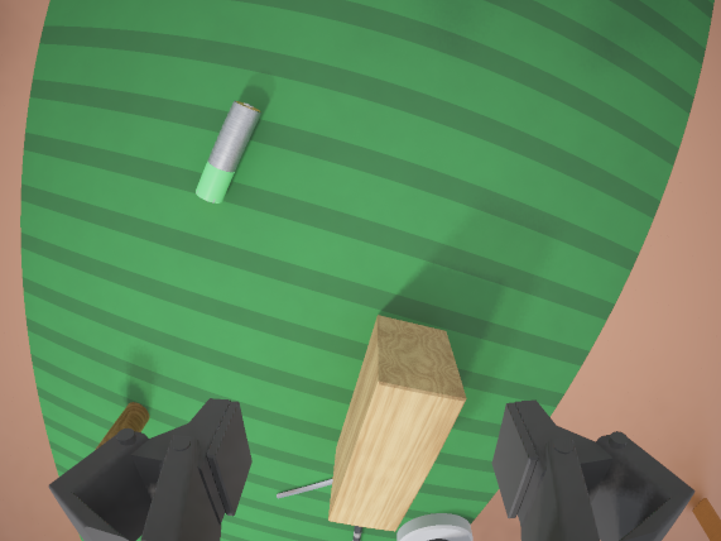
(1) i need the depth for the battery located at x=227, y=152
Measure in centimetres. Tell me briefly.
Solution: About 26 cm from the camera.
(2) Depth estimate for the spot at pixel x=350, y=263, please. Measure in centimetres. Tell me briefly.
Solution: Estimated at 30 cm.
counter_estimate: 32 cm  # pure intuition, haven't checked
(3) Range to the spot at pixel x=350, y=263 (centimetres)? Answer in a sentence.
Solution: The depth is 30 cm.
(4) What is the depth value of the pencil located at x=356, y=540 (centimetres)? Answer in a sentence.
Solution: I'd estimate 41 cm.
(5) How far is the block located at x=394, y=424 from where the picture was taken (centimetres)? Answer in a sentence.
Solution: It's roughly 24 cm from the lens.
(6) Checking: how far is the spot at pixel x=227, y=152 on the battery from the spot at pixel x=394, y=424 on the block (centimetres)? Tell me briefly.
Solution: Just about 21 cm.
